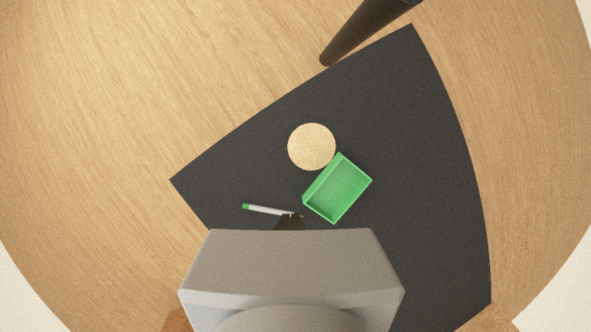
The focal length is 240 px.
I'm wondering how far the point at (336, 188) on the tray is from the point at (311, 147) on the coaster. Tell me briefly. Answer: roughly 9.5 cm
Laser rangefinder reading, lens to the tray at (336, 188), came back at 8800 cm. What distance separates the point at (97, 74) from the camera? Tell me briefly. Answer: About 113.9 cm from the camera.
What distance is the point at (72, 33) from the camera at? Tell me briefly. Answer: Roughly 102.3 cm.
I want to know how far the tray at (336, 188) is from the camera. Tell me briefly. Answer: That 8800 cm doesn't fit this picture. I'd estimate 45.1 cm.
